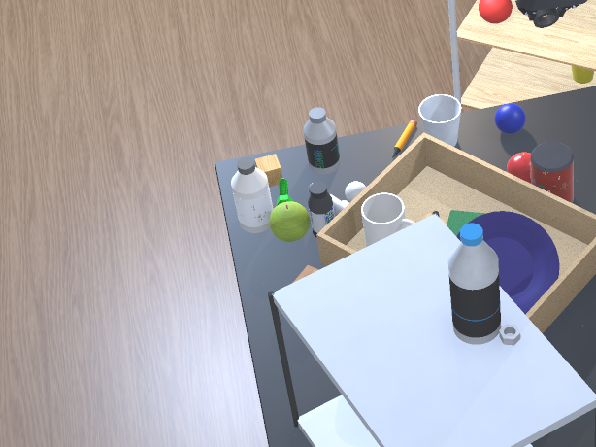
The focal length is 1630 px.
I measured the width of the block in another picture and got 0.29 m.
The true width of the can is 0.07 m.
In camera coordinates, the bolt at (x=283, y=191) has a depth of 2.91 m.
